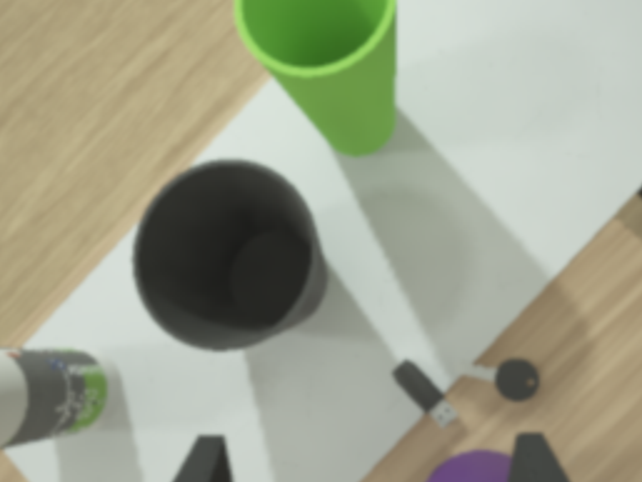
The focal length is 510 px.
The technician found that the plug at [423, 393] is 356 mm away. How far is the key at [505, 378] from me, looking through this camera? 353 mm
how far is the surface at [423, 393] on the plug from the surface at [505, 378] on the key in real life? 62 mm
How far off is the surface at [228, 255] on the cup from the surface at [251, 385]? 104 mm
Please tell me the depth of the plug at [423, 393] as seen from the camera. 356 mm
